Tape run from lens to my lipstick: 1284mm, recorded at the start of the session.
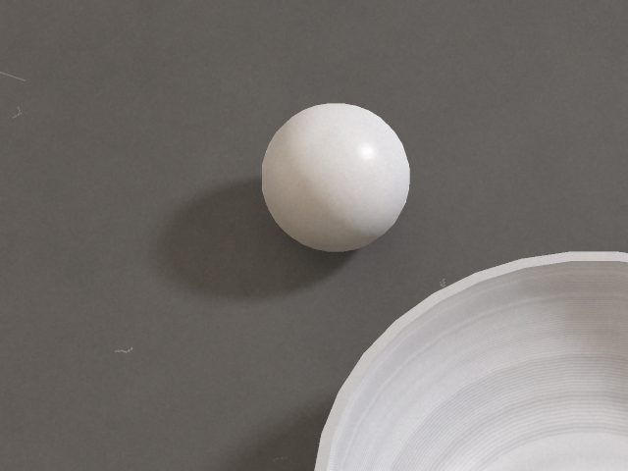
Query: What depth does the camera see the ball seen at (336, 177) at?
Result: about 608mm
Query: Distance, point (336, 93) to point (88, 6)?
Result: about 85mm
